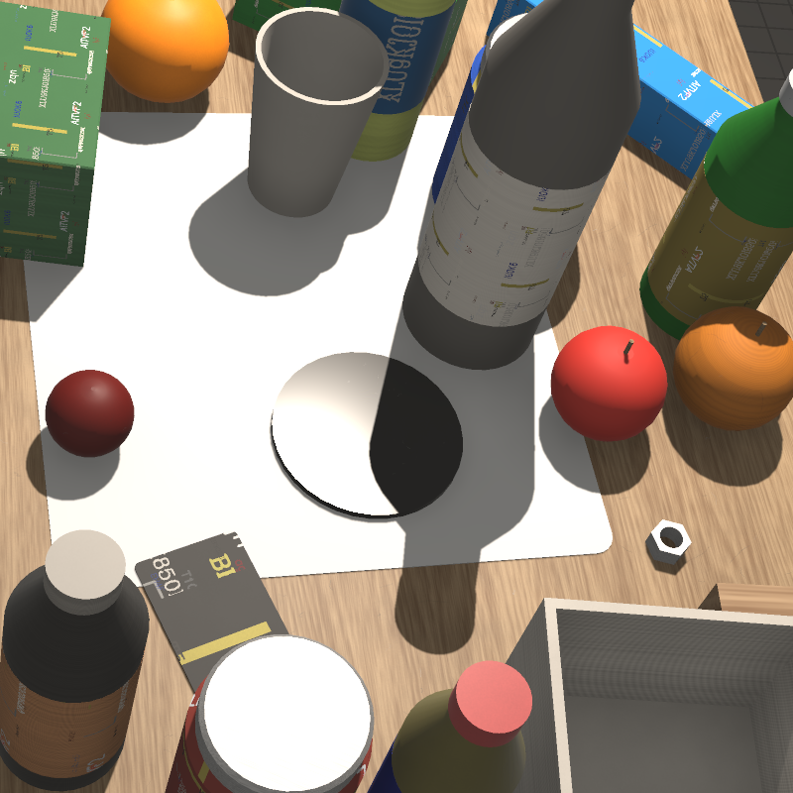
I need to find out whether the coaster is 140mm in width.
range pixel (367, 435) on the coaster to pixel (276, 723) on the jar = 257mm.
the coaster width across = 100mm.
